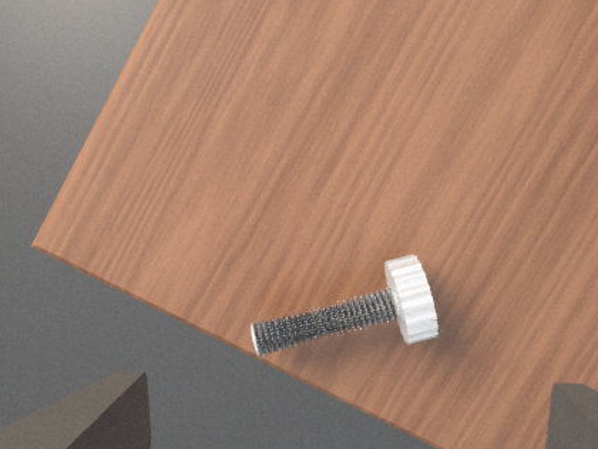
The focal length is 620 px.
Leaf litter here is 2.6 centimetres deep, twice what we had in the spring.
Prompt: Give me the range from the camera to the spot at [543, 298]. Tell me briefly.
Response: The depth is 22.5 centimetres.

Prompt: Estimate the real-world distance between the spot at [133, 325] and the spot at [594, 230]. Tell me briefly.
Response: About 94.3 centimetres.

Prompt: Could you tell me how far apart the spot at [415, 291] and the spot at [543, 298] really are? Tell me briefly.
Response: Approximately 6.3 centimetres.

